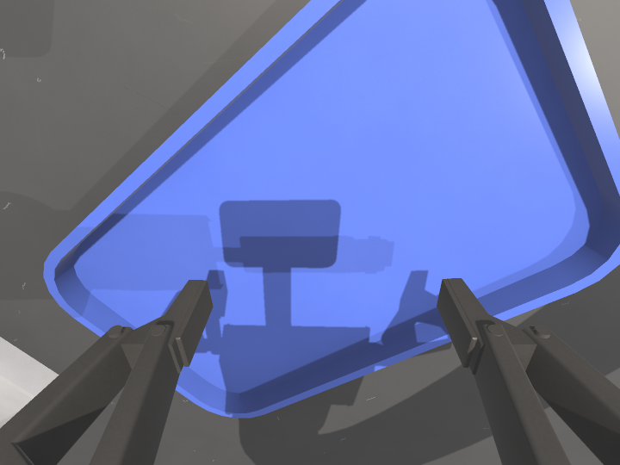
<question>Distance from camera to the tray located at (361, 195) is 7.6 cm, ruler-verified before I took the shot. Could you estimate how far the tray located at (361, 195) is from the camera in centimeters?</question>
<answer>7.6 cm</answer>
